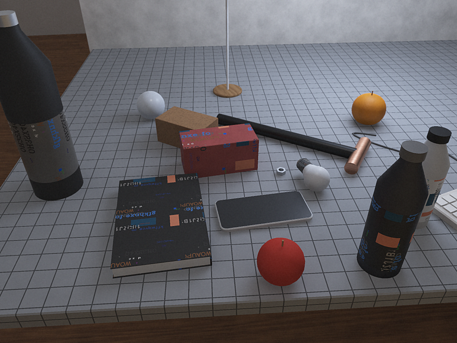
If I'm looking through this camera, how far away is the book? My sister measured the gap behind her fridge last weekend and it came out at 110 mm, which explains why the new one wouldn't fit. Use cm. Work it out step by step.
True size ≈ 14.3 cm
Endpoints: (114, 229), (204, 218)
Size in the image = √((204 − 114)² + (229 − 218)²) = 91 px
Focal length ≈ 390 px
Distance = focal length × true size ÷ size in the image = 390 × 14.3 ÷ 91 = 61.3 cm
